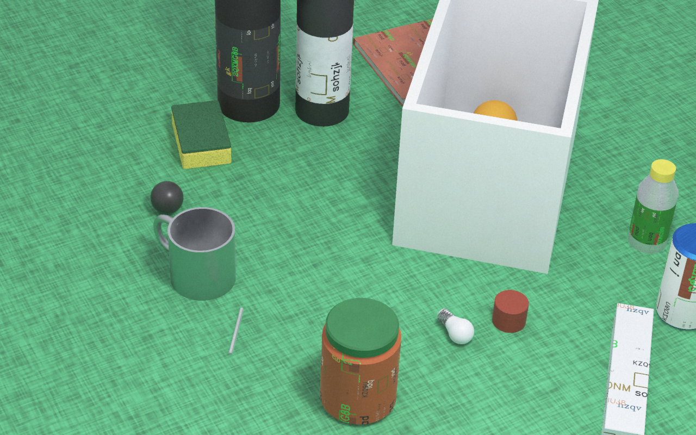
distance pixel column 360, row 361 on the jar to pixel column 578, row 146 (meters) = 0.61
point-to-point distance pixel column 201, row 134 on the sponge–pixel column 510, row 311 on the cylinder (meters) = 0.5
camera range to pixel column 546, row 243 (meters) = 1.88
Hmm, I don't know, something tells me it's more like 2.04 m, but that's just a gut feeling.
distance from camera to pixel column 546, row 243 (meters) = 1.88
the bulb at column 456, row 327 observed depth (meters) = 1.8
